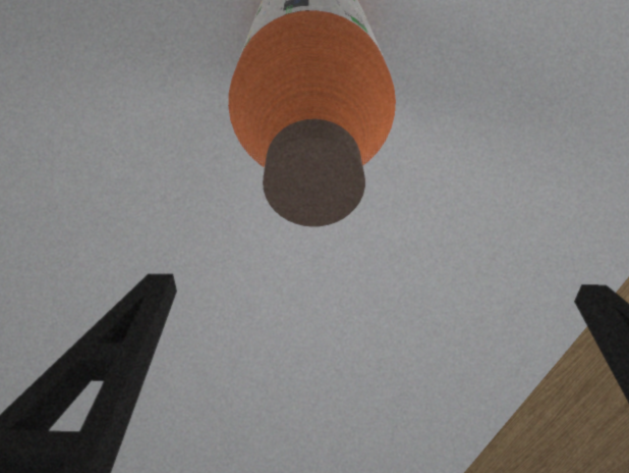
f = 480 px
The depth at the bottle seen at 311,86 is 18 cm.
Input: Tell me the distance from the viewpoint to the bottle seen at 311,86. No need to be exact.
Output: 18 cm
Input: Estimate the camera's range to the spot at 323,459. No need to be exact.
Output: approx. 69 cm
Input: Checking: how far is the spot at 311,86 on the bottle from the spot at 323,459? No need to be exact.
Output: approx. 63 cm
